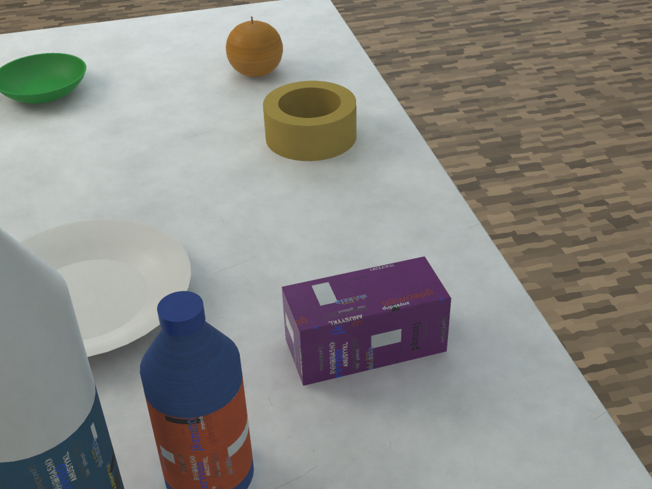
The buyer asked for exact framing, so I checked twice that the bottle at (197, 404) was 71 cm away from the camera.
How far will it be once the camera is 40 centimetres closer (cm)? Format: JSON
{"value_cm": 31}

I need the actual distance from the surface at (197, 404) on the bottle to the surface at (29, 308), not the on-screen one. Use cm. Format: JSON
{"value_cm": 19.6}

